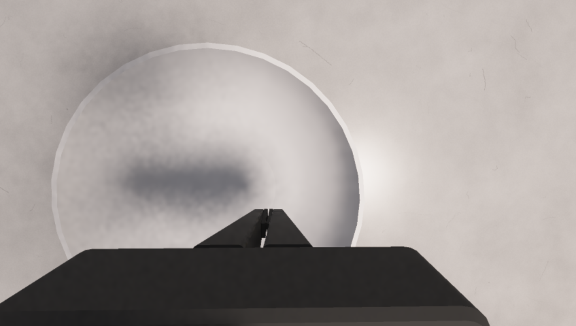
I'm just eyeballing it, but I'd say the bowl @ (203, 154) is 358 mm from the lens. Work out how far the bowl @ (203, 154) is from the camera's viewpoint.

About 196 mm.

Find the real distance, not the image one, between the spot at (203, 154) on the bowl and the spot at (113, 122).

About 61 mm.

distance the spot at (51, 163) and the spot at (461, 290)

About 358 mm.

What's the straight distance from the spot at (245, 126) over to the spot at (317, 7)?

About 107 mm.

